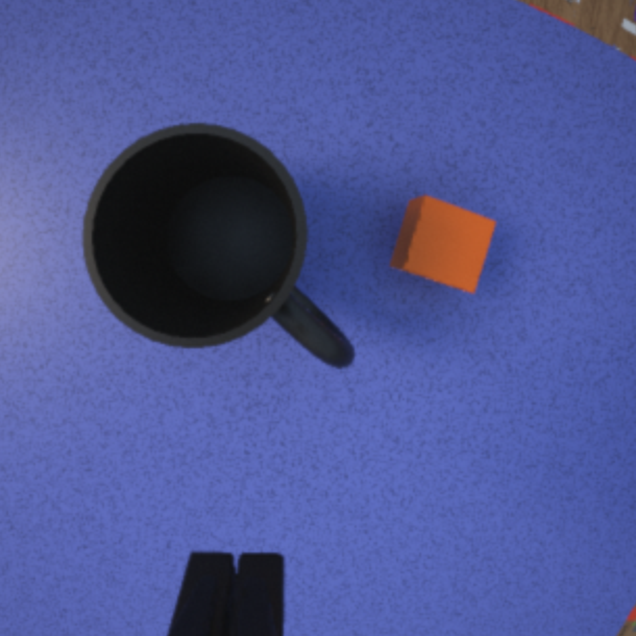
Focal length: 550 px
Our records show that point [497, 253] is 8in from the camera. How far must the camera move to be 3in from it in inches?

5in

